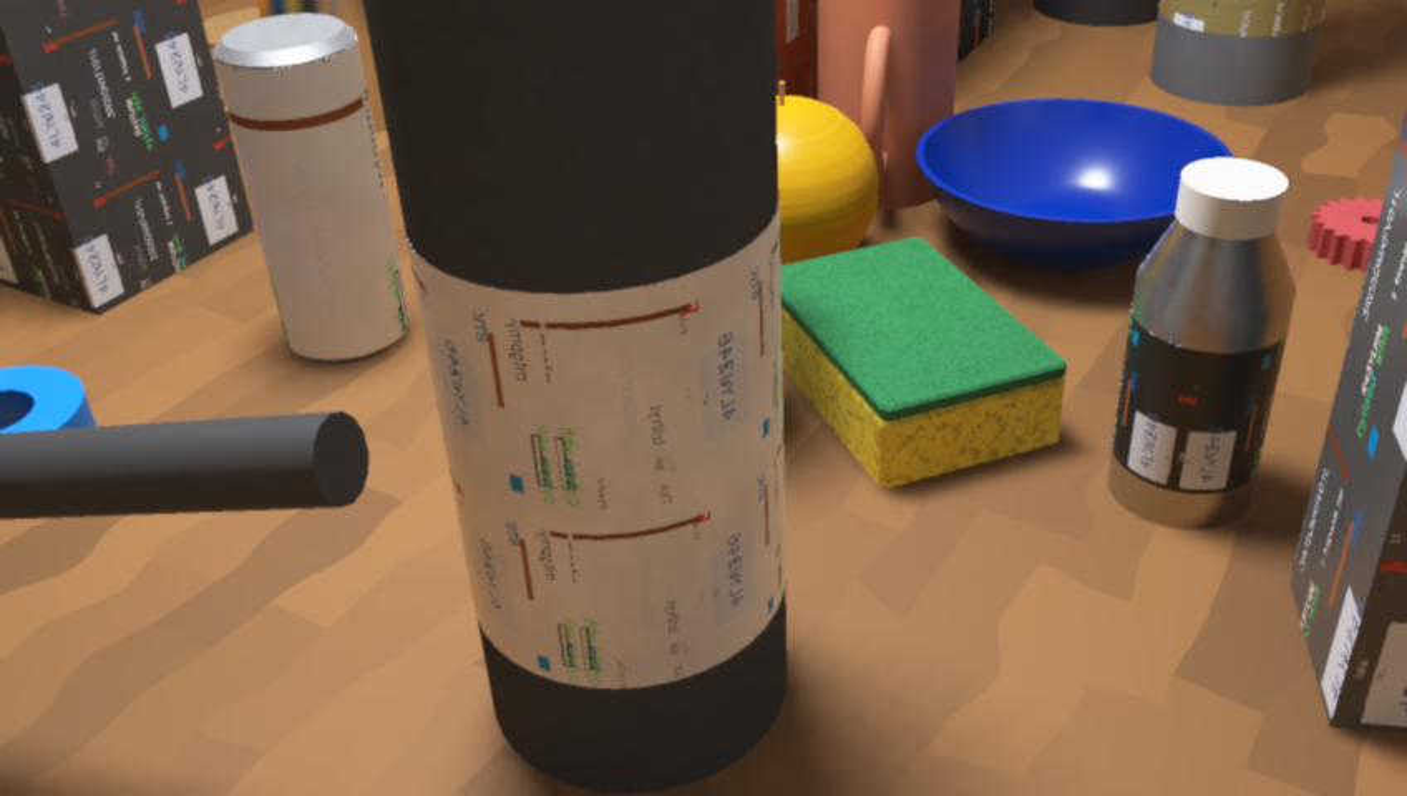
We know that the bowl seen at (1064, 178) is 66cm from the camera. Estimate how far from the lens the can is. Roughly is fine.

The z-distance from the camera to the can is 52cm.

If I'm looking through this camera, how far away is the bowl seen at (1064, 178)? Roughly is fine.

The depth of the bowl seen at (1064, 178) is 66cm.

